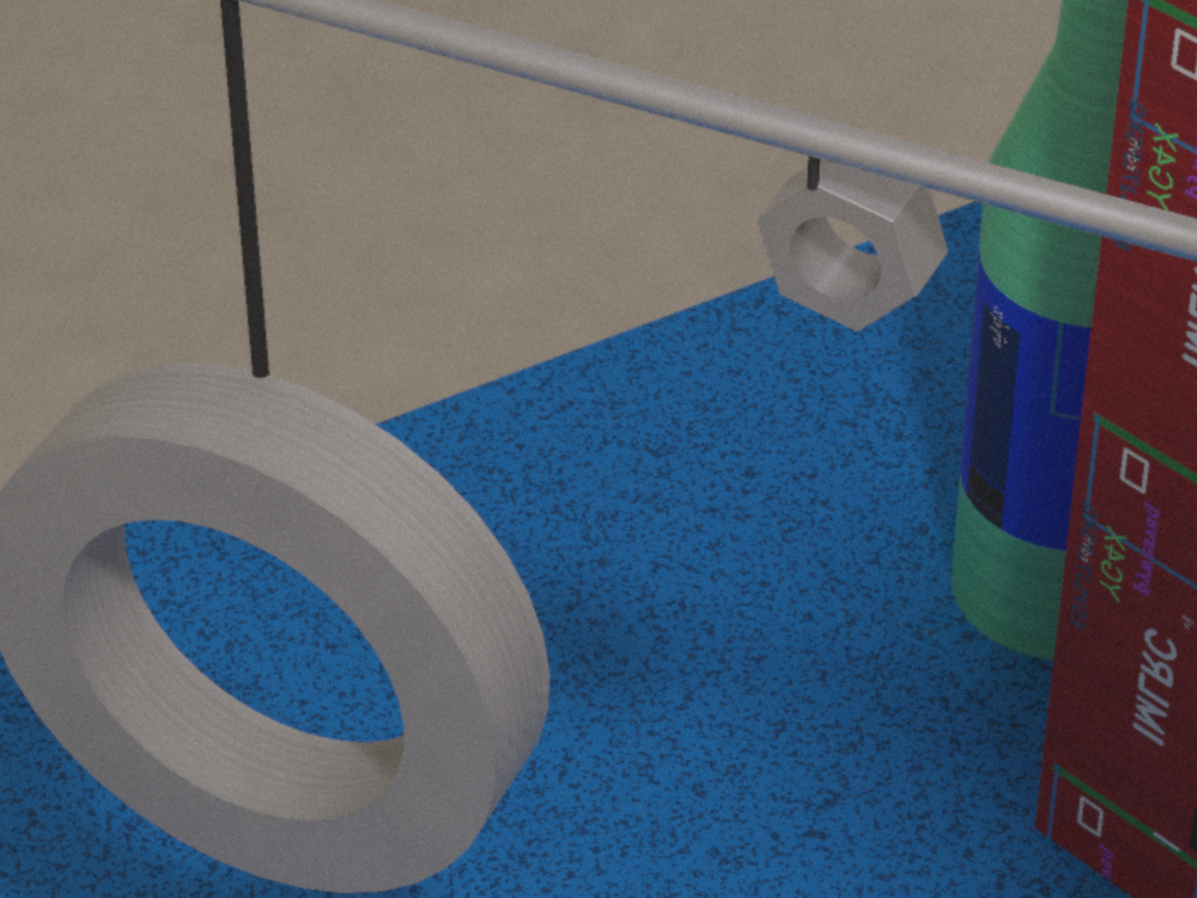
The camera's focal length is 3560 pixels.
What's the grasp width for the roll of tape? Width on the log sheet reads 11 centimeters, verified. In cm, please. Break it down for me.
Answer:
Actual span ≈ 11.0 cm, as given
There's nothing to calculate: the width is 11.0 cm.
